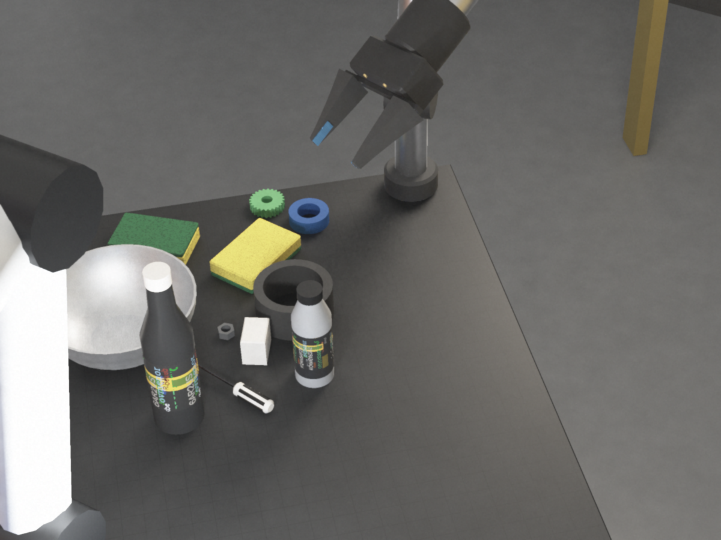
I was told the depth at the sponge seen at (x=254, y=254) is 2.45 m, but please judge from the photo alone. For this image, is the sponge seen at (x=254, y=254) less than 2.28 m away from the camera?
Yes.
